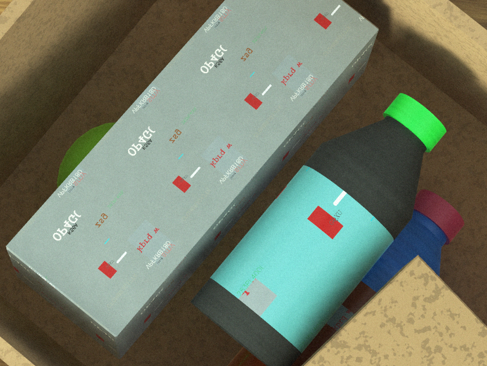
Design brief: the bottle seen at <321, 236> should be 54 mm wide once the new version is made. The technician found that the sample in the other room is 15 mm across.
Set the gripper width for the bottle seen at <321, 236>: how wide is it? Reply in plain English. Probably around 57 mm.
